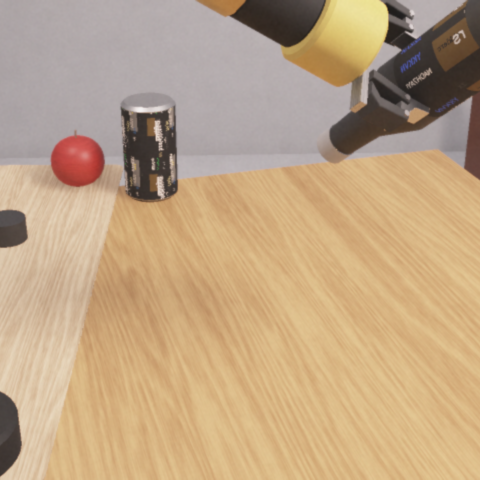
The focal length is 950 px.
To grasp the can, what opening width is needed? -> 64mm.
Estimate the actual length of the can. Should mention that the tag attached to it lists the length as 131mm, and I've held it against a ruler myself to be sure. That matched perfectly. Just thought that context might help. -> 131mm.
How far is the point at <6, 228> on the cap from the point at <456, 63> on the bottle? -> 562mm.
